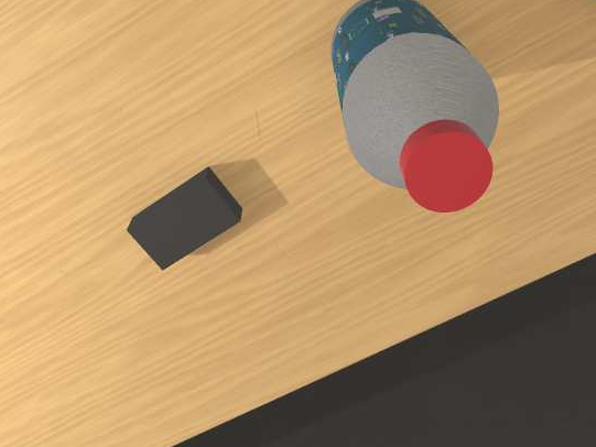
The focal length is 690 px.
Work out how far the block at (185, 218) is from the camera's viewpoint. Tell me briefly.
Around 43.6 cm.
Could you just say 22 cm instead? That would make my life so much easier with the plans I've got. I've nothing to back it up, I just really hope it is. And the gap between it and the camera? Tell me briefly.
About 43.6 cm.
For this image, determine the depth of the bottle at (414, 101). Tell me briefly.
Looks like 25.6 cm.
